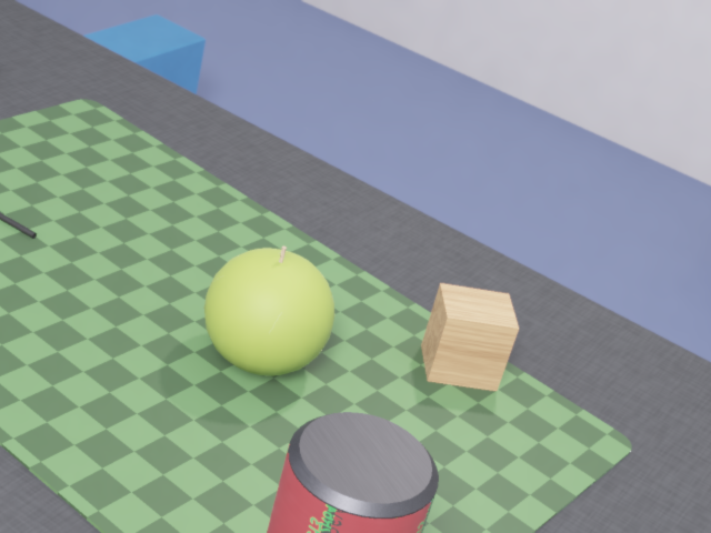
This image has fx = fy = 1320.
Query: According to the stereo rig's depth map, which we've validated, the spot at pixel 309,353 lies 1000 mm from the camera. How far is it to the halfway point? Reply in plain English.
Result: It works out to 500 mm.
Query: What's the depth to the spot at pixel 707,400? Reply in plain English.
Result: 1148 mm.
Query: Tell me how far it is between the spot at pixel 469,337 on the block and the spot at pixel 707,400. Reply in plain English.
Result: Straight line: 240 mm.
